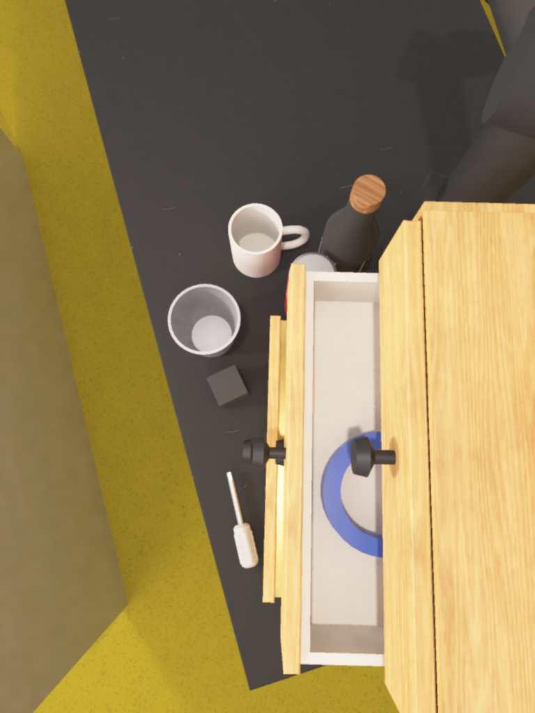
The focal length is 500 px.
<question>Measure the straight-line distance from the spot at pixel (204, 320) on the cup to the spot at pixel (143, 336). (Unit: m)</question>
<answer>0.785m</answer>
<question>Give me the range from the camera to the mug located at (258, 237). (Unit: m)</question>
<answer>0.689m</answer>
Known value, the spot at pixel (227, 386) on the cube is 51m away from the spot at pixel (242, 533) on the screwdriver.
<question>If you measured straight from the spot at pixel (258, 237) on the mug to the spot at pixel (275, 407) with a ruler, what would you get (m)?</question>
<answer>0.254m</answer>
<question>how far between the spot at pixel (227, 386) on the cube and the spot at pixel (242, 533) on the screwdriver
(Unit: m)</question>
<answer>I think there's been a mix-up: it looks like 0.177m, not 51m.</answer>
